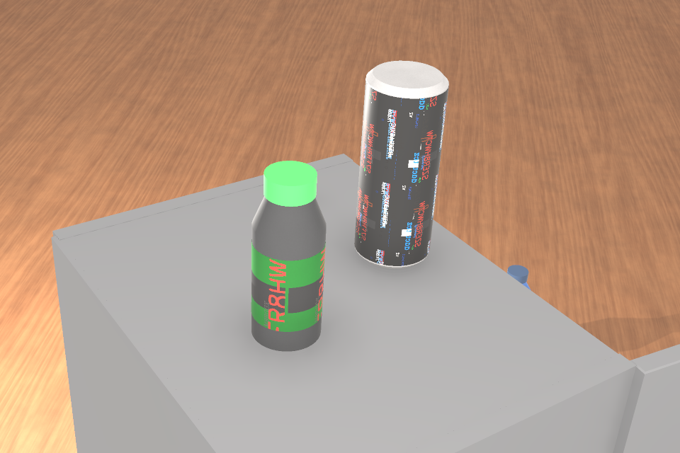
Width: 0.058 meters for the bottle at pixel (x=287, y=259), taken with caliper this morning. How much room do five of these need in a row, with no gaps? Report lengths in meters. 0.29
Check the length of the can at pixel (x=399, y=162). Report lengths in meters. 0.192
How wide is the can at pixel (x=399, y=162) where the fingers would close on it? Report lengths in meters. 0.071
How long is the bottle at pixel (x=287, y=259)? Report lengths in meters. 0.16
